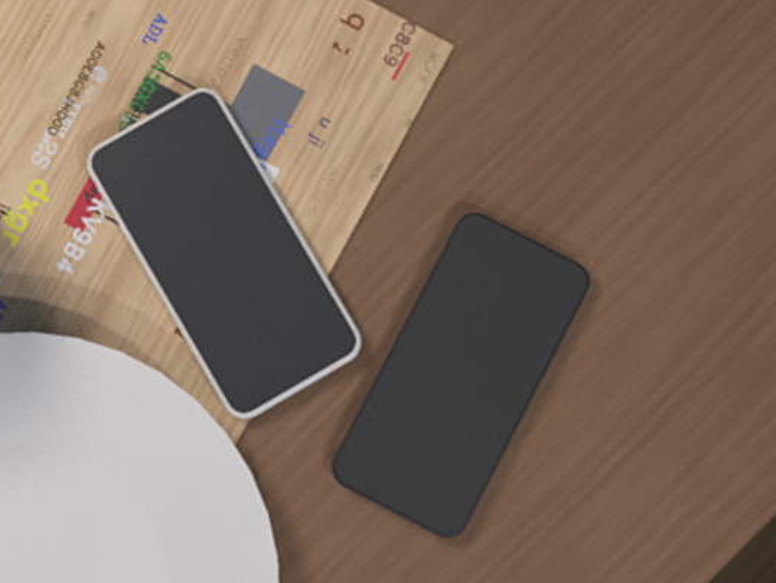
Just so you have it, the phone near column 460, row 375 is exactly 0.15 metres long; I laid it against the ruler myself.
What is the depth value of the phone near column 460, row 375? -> The depth is 1.58 metres.
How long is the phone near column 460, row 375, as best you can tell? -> It's 0.15 metres long.
